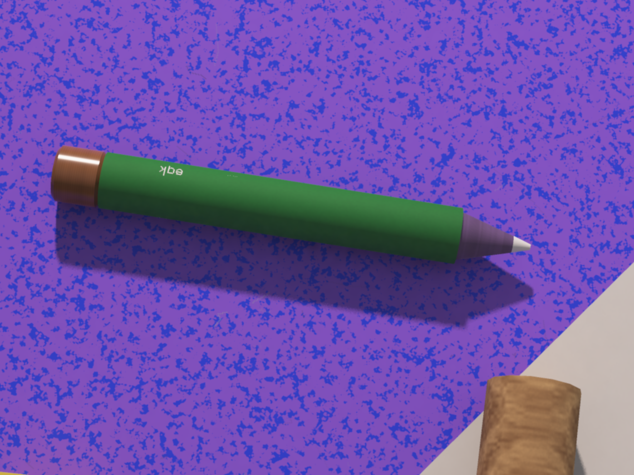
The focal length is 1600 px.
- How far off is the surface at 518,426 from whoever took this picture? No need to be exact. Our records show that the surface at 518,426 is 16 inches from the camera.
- 16 inches, going by the figure you gave.
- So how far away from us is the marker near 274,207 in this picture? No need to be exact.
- That's 17 inches.
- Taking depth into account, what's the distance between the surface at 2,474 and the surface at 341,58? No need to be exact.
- It comes to 6 inches.
